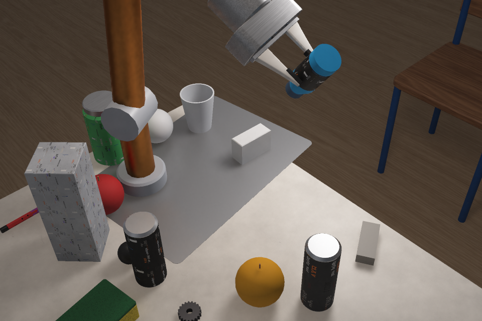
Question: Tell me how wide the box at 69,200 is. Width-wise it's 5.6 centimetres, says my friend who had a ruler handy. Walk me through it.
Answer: Actual size = 5.6 cm (your figure)
No estimate is needed, so the answer is 5.6 cm.
